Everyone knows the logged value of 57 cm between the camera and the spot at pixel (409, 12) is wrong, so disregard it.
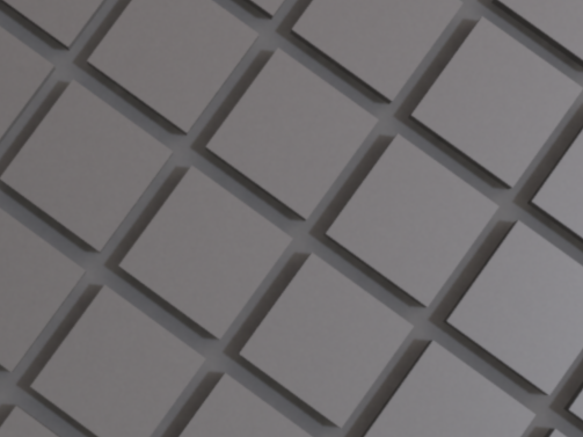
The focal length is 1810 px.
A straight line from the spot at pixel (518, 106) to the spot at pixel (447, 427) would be 4 cm long.
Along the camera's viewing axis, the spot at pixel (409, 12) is 24 cm out.
